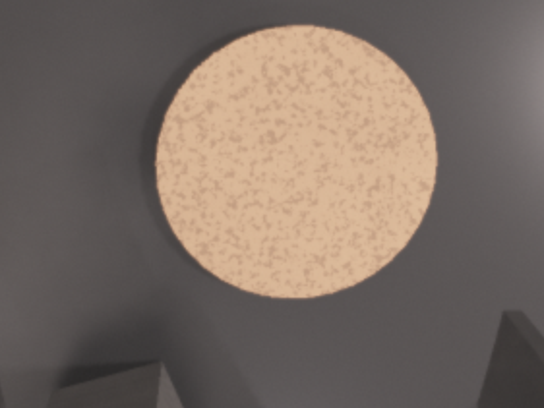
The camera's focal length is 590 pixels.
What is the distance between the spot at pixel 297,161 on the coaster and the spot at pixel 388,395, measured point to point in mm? 104
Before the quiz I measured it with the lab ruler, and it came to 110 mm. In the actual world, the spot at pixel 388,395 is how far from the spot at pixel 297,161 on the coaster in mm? 110
